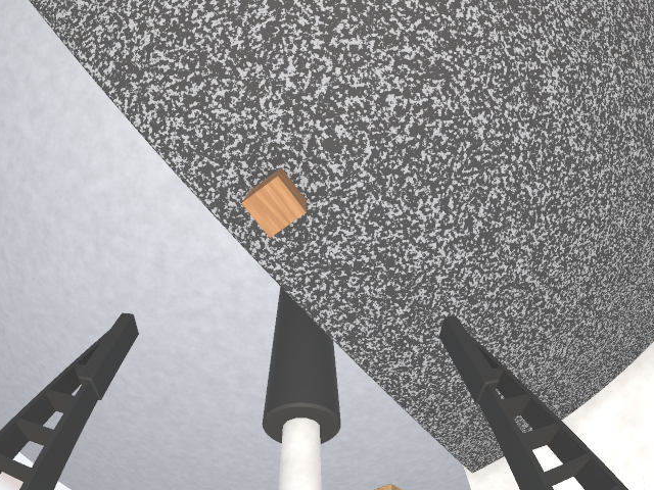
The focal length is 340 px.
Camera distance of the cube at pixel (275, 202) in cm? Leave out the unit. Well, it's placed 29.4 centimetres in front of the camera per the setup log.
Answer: 29.4
